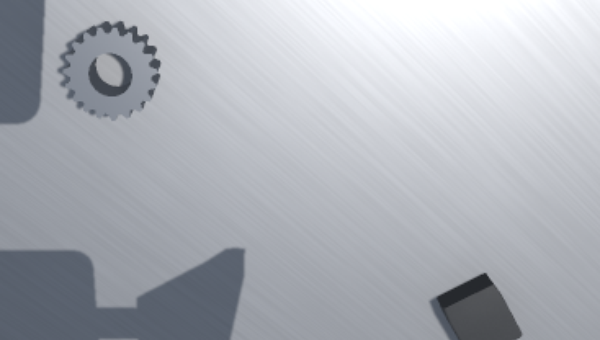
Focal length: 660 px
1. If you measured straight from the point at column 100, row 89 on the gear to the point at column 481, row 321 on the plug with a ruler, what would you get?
approximately 15.3 cm
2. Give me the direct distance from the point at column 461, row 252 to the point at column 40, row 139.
approximately 15 cm
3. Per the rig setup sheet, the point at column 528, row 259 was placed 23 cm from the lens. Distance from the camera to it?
23 cm
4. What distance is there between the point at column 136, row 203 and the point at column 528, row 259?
approximately 13.1 cm
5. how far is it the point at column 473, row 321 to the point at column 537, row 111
approximately 7.1 cm
